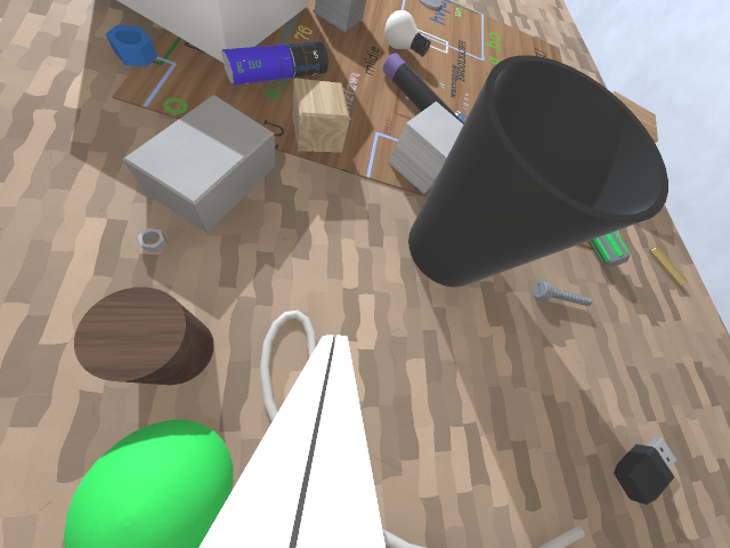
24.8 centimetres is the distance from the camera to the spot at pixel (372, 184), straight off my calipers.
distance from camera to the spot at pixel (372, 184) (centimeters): 24.8
